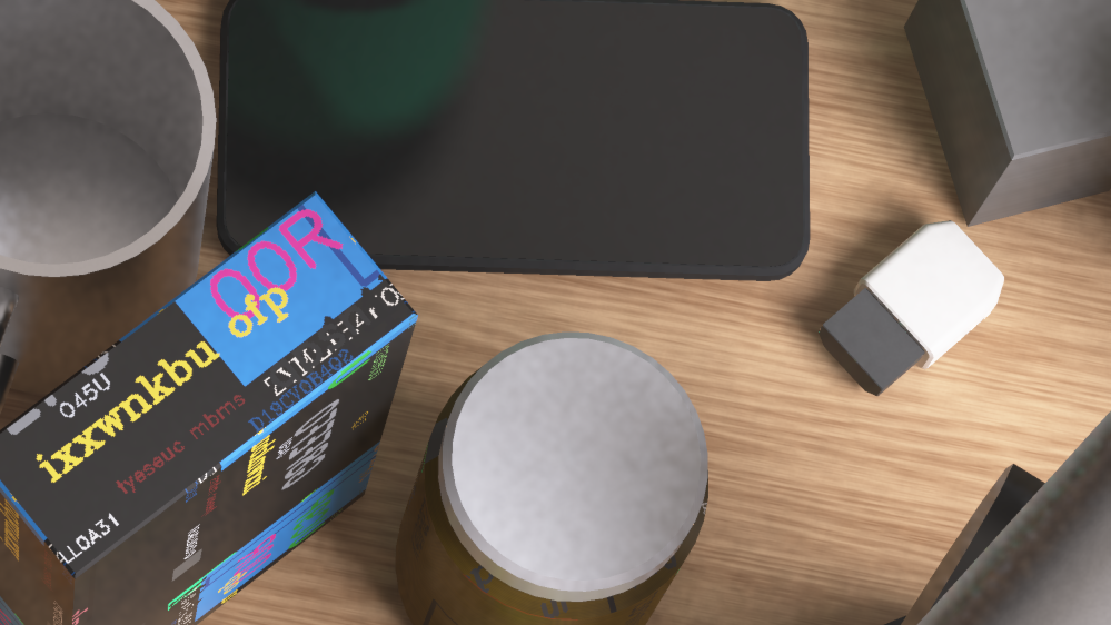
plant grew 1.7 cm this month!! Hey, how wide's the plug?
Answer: Roughly 2.7 cm.
